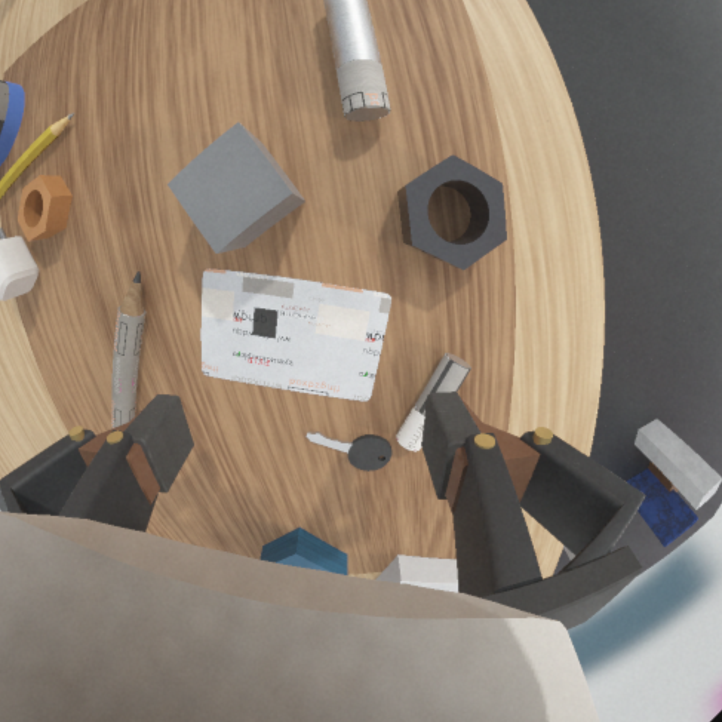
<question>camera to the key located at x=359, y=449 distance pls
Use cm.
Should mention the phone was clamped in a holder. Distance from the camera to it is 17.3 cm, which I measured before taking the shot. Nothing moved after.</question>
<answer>17.3 cm</answer>
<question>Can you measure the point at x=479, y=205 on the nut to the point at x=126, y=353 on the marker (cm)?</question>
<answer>18 cm</answer>
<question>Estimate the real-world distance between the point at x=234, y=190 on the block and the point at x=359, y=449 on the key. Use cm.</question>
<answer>14 cm</answer>
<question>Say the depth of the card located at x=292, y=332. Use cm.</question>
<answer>14.7 cm</answer>
